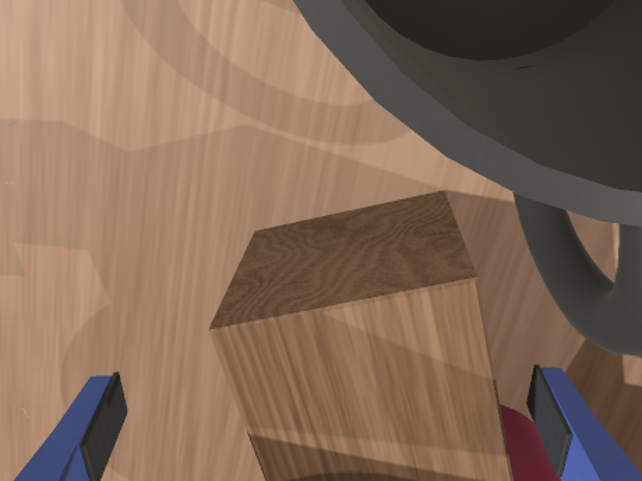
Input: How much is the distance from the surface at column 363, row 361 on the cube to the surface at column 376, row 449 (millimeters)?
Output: 23 mm.
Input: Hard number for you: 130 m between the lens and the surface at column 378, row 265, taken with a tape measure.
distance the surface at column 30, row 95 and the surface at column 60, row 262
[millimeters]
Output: 49 mm.
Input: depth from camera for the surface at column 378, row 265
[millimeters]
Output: About 129 mm, going by the photo. Is 130 m a typo?
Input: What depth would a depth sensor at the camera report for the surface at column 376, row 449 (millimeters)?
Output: 130 mm.
